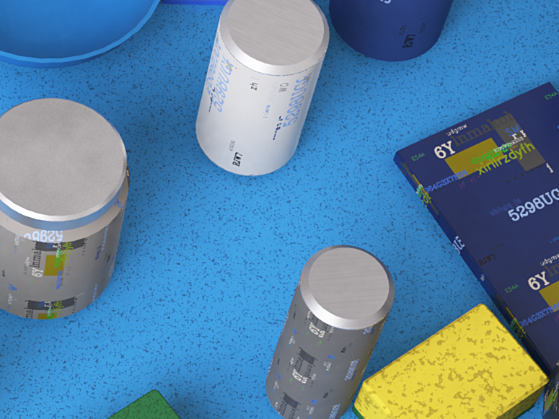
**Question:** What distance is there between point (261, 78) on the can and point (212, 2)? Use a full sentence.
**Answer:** The distance from point (261, 78) on the can to point (212, 2) is 0.6 feet.

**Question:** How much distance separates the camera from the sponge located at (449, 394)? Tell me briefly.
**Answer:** The depth at the sponge located at (449, 394) is 4.3 feet.

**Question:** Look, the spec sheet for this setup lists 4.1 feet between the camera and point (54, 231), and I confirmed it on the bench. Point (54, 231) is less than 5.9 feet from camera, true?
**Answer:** Yes

